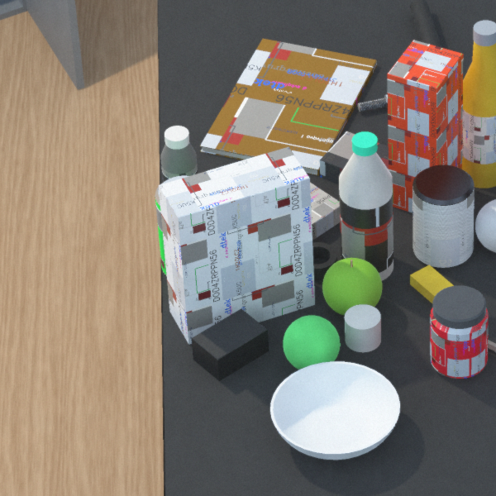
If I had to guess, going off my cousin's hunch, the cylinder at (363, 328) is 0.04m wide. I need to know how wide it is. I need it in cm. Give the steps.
Depth ≈ 316.3 cm
Edge pixels: (345, 328), (380, 328)
Span in pixels = 380 - 345 = 35 px
Focal length ≈ 2690 px
Real span = depth × span in pixels / focal length = 316.3 × 35 / 2690 = 4.1 cm
